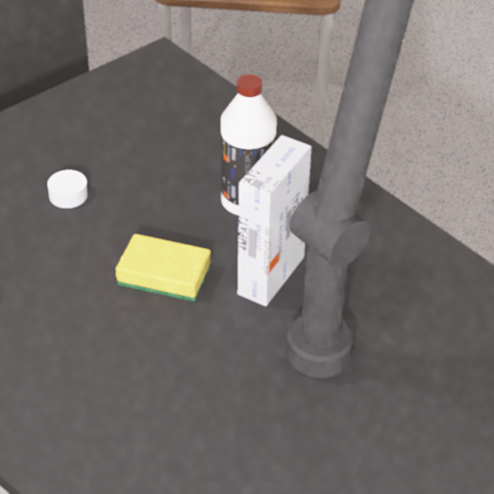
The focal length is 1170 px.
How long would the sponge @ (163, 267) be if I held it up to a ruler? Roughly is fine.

Probably 10 cm.

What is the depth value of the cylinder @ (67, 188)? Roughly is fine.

Maybe 148 cm.

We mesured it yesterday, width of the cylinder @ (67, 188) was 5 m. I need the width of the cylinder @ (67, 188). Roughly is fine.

I think there's been a mix-up: it looks like 5 cm, not 5 m.

